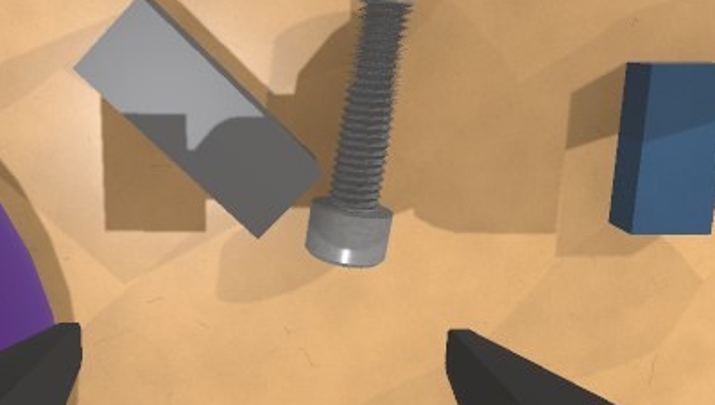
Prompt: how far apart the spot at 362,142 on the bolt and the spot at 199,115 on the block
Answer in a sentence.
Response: That's roughly 1.9 inches.

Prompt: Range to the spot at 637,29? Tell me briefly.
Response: Depth: 8.8 inches.

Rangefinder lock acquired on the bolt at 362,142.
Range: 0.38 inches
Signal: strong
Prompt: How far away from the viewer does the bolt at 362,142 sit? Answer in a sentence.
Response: That 0.38 inches doesn't fit this picture. I'd estimate 7.8 inches.

